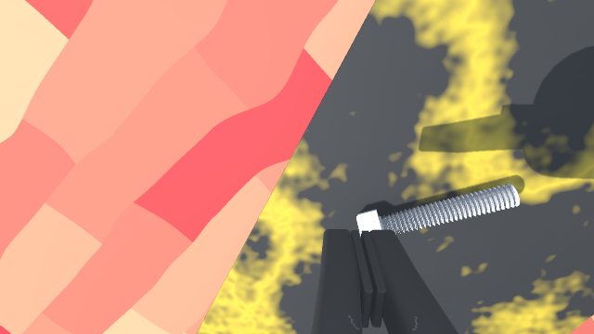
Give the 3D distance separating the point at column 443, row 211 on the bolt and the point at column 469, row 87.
6 cm
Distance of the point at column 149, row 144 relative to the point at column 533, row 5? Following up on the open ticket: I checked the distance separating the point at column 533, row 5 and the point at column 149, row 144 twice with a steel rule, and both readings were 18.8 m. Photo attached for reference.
That 18.8 m doesn't fit this picture. I'd estimate 18.8 cm.
